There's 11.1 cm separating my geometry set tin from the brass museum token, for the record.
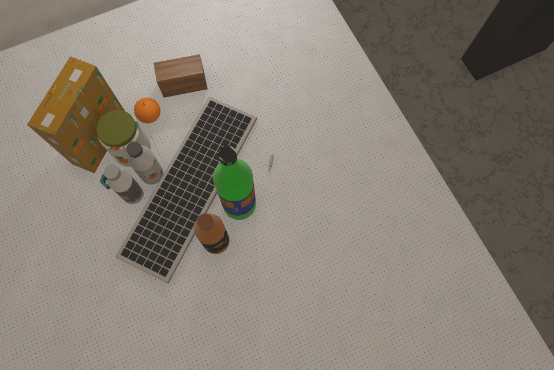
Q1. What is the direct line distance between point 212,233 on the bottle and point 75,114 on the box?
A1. roughly 36.2 cm

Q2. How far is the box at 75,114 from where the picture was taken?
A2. roughly 92.6 cm

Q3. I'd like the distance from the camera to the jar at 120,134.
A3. roughly 98 cm

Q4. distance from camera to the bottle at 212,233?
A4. roughly 89.1 cm

